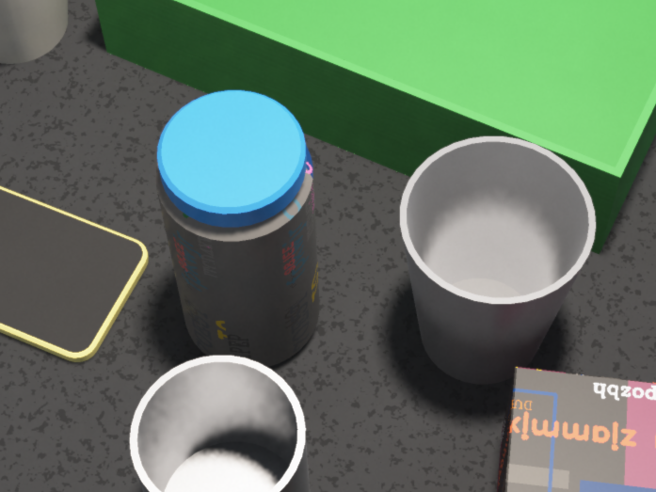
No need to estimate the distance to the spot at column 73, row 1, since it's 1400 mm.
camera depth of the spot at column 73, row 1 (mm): 1400
